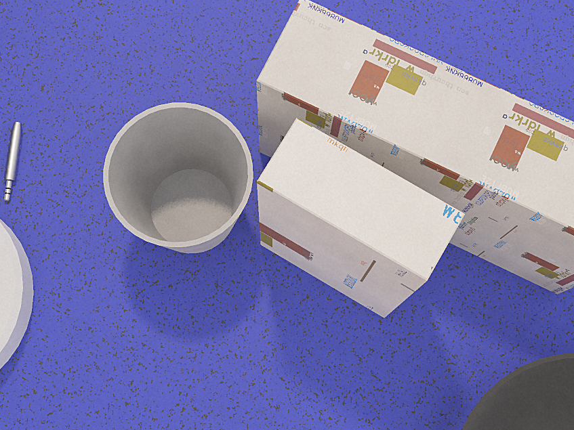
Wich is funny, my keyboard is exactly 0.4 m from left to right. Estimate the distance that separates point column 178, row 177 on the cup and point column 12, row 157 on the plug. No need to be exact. They're about 0.11 m apart.
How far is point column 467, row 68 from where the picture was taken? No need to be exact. I'd say 0.66 m.
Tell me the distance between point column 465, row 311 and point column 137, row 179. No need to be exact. They're about 0.23 m apart.
